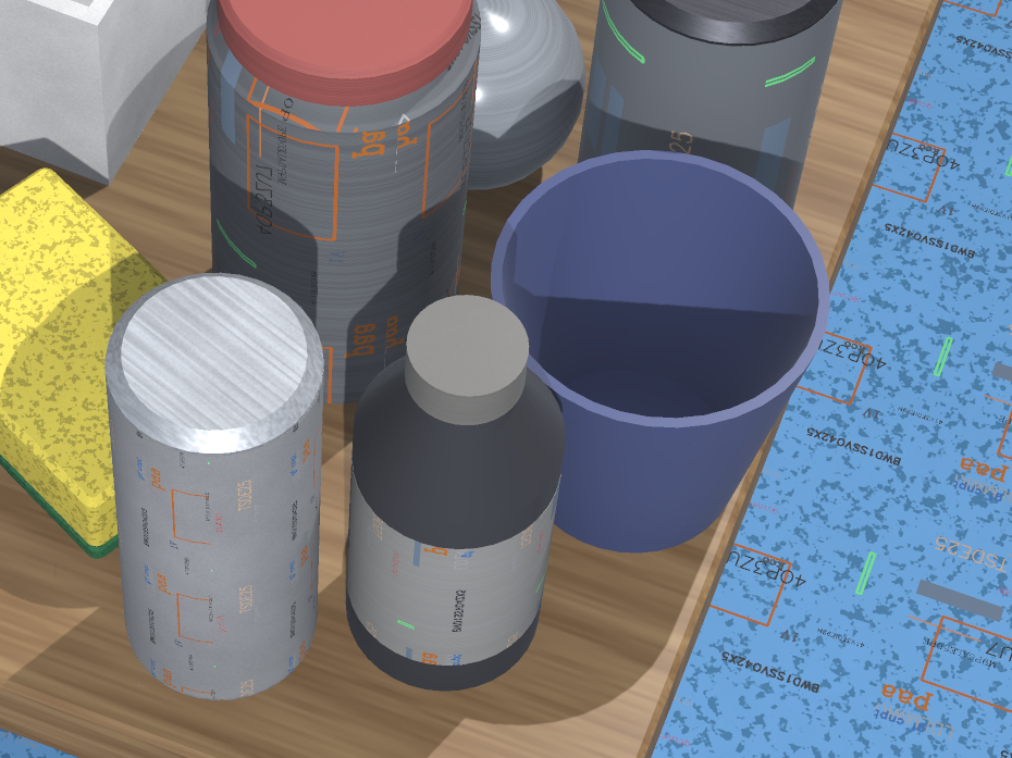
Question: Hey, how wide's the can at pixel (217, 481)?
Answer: Approx. 2 inches.

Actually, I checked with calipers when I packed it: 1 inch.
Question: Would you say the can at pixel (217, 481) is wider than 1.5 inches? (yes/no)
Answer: No.

